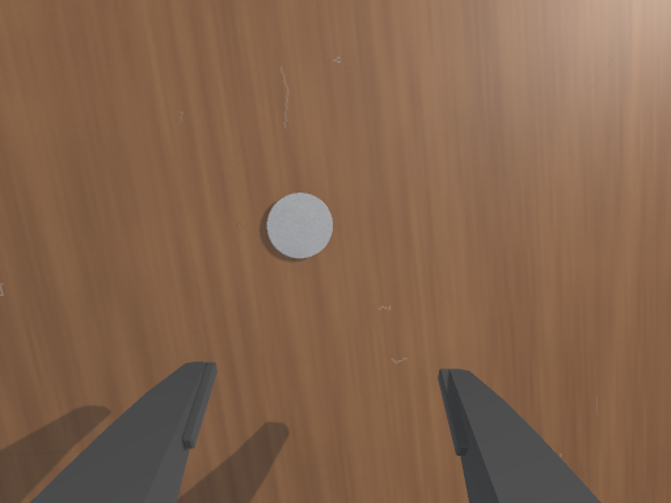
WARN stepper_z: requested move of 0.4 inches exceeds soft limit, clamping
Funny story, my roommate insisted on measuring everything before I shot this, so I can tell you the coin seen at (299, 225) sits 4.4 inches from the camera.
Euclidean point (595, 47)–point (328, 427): 4.9 inches.
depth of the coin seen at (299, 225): 4.4 inches.
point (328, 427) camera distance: 4.8 inches.
